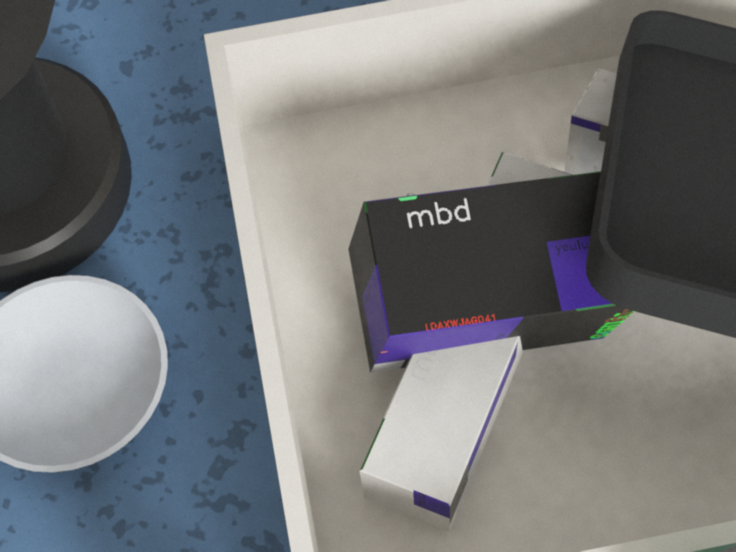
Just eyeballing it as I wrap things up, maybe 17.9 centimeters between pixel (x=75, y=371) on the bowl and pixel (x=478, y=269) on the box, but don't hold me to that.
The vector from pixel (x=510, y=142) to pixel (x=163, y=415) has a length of 23.2 centimeters.
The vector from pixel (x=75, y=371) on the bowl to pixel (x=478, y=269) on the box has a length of 21.4 centimeters.
